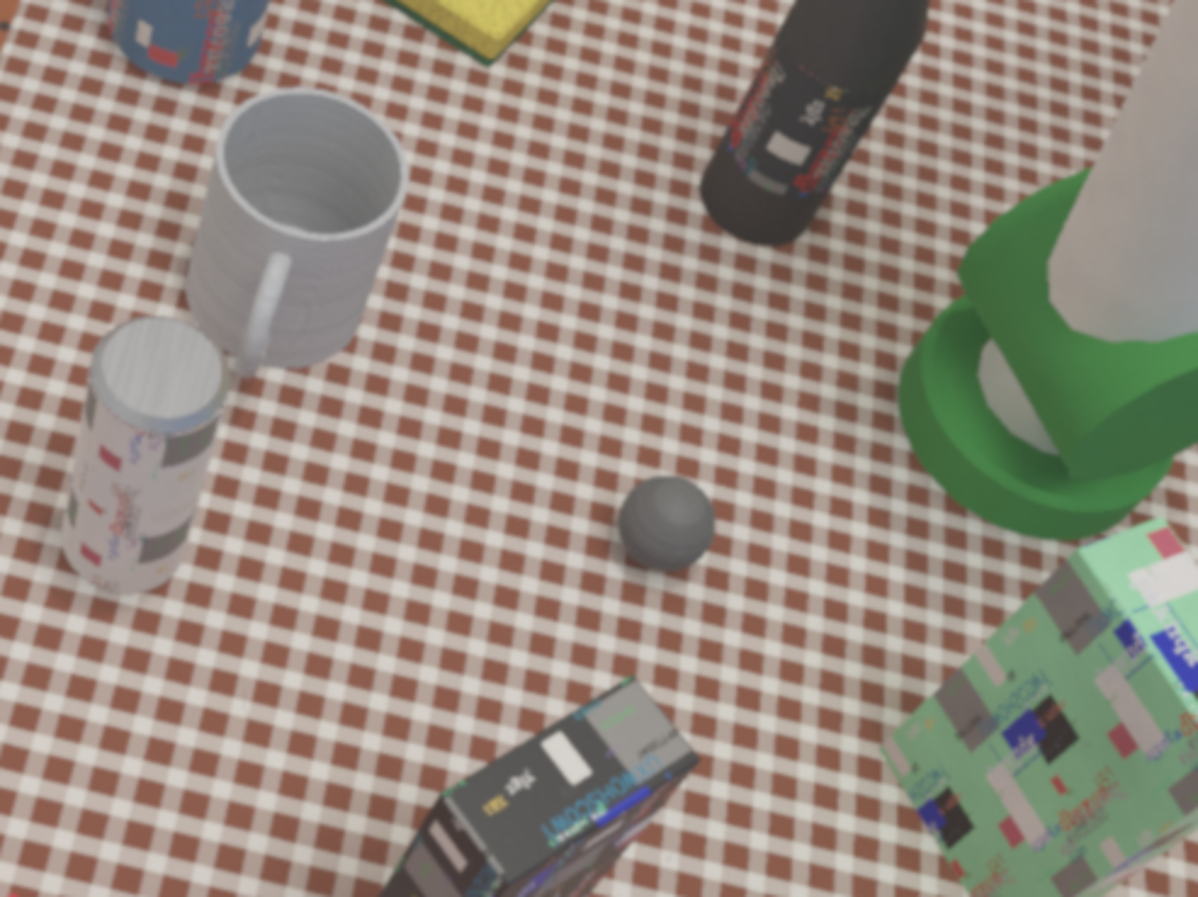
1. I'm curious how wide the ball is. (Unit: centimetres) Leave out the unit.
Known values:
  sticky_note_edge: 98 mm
4.2
